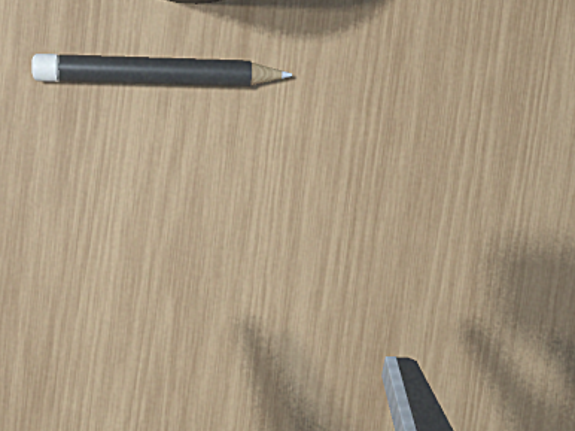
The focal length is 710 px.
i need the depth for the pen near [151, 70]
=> about 0.273 meters
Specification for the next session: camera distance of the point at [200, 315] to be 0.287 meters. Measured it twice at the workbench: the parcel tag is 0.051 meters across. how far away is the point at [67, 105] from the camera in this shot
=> about 0.279 meters
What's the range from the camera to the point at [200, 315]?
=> about 0.296 meters
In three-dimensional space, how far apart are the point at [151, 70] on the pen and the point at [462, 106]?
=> about 0.132 meters
